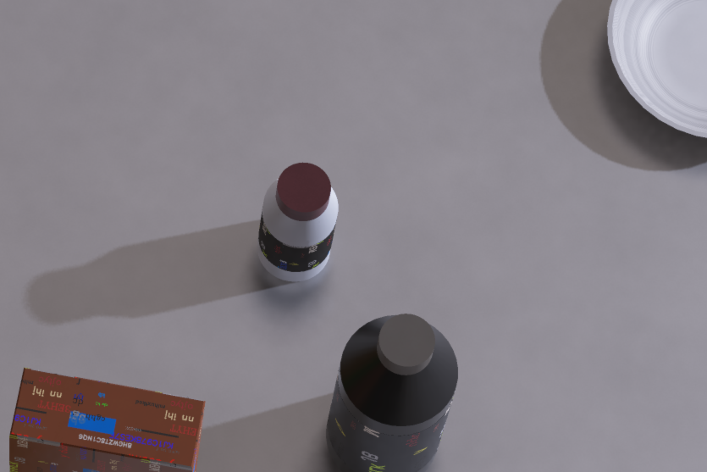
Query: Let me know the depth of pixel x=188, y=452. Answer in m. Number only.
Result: 2.01
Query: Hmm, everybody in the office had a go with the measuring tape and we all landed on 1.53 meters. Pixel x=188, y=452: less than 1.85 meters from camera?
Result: Yep.
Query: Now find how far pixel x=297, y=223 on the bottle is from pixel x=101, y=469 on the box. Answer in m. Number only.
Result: 0.17
